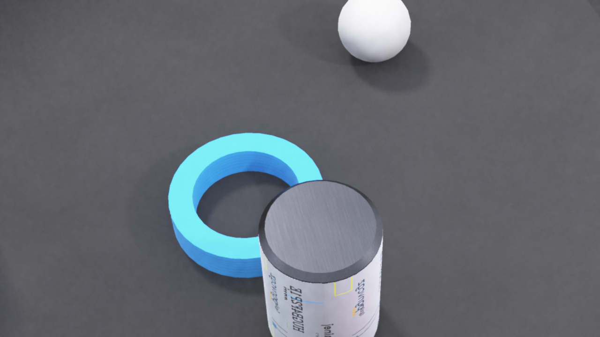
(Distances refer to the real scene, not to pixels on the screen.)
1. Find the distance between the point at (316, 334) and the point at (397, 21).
27.5cm
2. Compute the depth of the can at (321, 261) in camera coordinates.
64.1cm
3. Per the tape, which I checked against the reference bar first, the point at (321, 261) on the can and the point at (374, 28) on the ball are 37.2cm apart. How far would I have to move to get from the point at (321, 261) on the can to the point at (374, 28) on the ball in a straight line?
37.2cm
